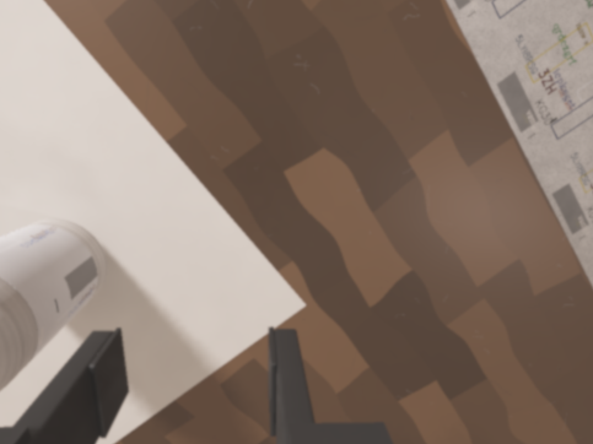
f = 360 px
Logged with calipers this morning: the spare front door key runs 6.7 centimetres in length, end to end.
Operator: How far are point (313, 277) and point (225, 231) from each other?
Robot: 6.5 centimetres.
